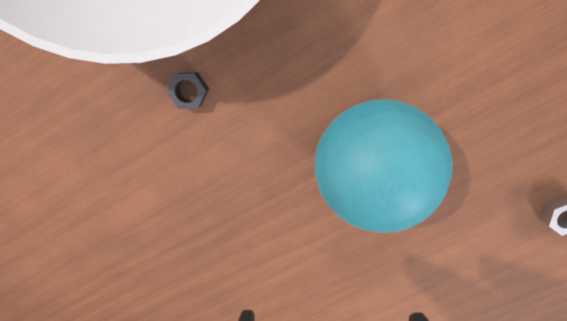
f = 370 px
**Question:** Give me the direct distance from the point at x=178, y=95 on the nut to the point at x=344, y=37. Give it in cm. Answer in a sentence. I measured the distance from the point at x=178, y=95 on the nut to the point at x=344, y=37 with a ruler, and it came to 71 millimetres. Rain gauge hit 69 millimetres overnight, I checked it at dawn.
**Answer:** The vector from the point at x=178, y=95 on the nut to the point at x=344, y=37 has a length of 7.1cm.

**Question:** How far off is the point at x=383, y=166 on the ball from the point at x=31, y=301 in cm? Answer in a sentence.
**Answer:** Taking depth into account, the point at x=383, y=166 on the ball and the point at x=31, y=301 are 18.9cm apart.

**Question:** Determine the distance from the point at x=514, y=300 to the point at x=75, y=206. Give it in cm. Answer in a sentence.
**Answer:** The straight-line distance between the point at x=514, y=300 and the point at x=75, y=206 is 21.6cm.

